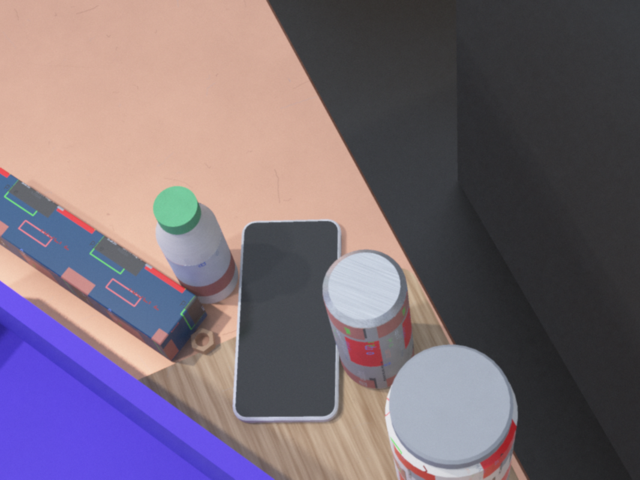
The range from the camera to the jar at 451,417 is 71 cm.
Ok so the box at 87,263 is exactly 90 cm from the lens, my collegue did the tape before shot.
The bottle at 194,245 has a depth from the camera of 83 cm.
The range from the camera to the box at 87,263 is 90 cm.
